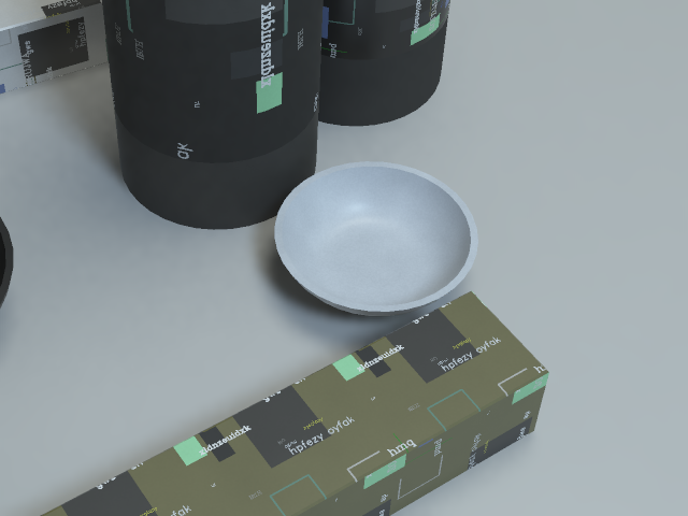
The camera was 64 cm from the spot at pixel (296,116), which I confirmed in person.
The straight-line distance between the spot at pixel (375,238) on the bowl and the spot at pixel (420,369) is 11.8 cm.
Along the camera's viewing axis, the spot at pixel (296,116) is 64 cm out.
